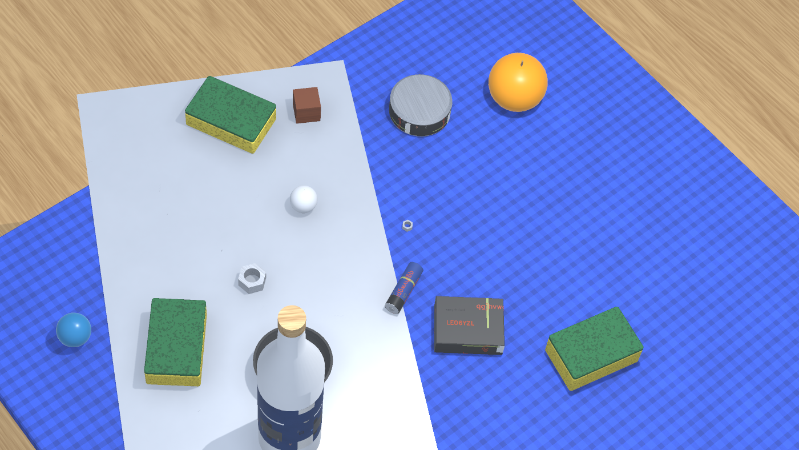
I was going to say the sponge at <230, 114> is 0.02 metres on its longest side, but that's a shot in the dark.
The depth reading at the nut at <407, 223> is 2.14 metres.
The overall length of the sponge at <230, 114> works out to 0.11 metres.
